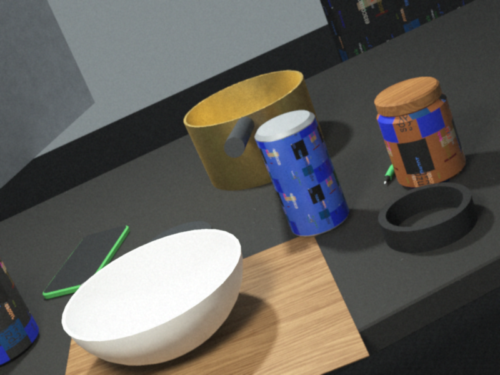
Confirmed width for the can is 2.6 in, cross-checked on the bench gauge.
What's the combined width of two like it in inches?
That would be 5.2 in.
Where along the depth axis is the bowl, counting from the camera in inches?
34.9 in from the camera.
